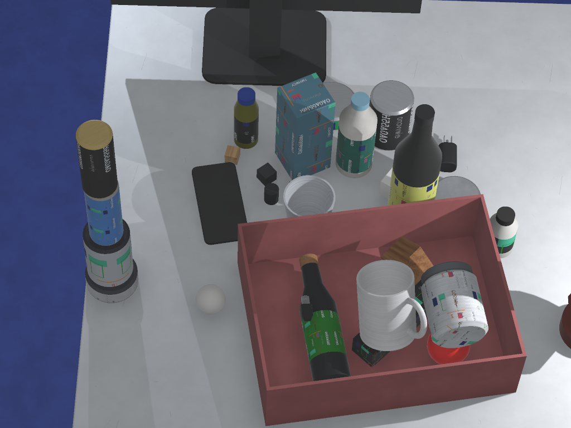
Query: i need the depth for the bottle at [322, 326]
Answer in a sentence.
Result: The depth is 271 cm.
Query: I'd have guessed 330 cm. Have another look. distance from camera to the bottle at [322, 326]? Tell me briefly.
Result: About 271 cm.
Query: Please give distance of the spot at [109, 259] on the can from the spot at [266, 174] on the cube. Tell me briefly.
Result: 35 cm or so.
